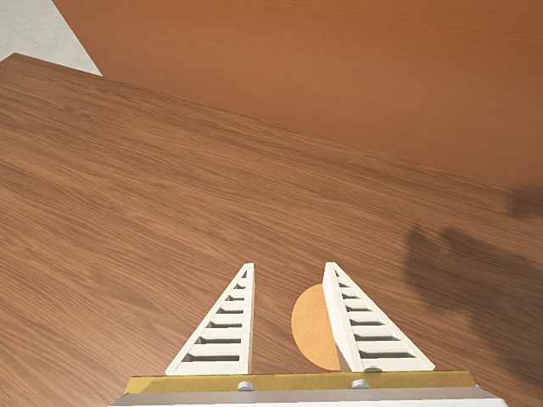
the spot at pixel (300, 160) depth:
47.2 centimetres
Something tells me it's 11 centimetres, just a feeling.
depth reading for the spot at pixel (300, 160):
47.2 centimetres
